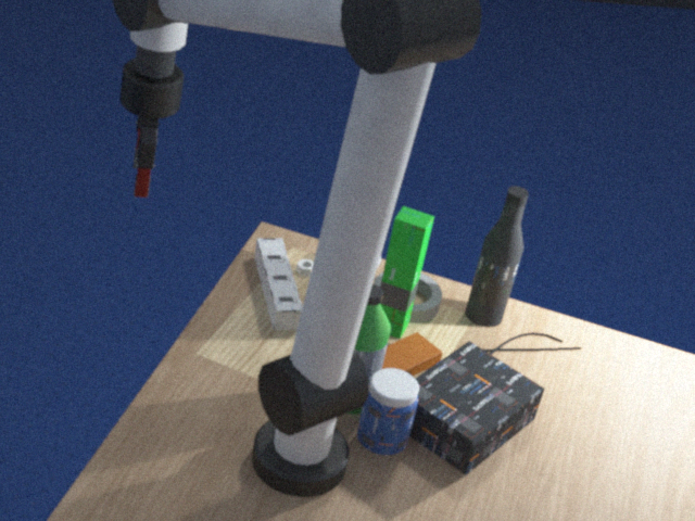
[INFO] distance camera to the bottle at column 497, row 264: 6 ft
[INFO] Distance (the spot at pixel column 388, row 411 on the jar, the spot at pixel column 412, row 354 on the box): 0.7 ft
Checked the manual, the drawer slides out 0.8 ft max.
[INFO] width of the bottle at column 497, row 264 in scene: 0.2 ft
